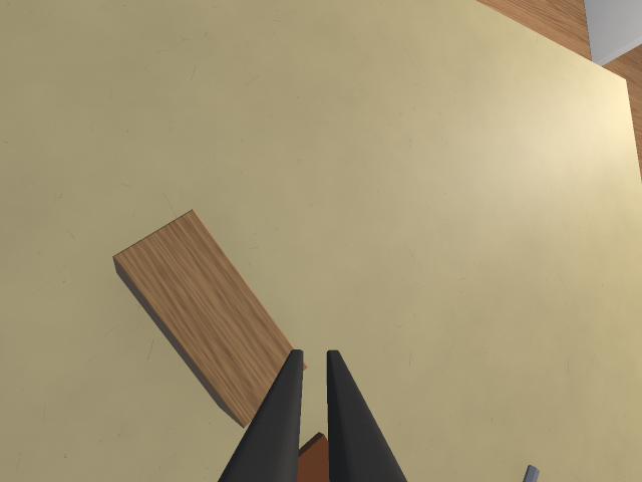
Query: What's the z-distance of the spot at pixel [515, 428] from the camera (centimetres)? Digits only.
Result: 33.8
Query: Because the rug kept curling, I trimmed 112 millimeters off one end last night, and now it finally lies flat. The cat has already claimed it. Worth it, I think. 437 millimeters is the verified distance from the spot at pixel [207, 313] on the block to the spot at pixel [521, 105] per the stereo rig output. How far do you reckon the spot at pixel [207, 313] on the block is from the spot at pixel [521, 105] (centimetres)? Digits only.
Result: 43.7
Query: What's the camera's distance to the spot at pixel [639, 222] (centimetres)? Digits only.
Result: 52.3
